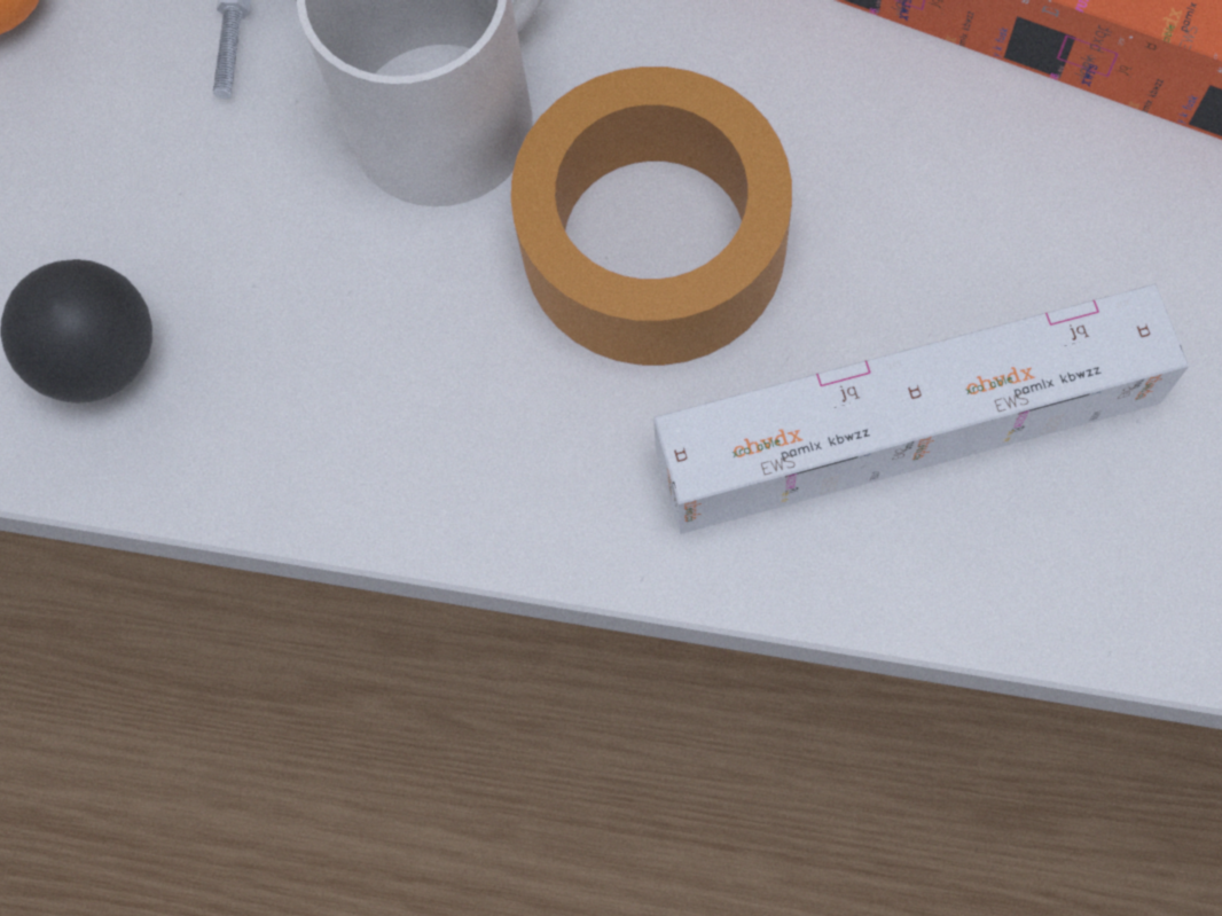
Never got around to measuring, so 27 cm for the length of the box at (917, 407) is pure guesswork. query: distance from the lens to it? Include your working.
Real size ≈ 20.5 cm
Opposite edges: (662, 476), (1177, 336)
Size in the image = √((1177 − 662)² + (476 − 336)²) = 534 px
Focal length ≈ 1690 px
Depth = focal length × real size ÷ size in the image = 1690 × 20.5 ÷ 534 = 64.9 cm
